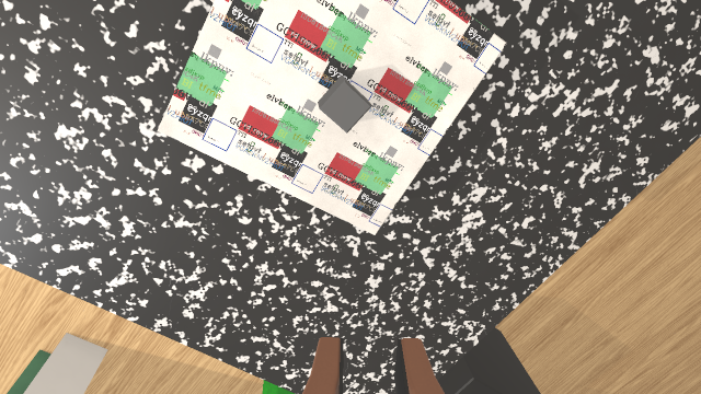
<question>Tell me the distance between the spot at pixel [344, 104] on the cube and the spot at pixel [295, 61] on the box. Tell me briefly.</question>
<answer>5.1 centimeters</answer>
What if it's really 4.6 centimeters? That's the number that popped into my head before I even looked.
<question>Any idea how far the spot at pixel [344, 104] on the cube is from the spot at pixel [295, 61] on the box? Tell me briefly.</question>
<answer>Somewhere around 5.1 centimeters.</answer>
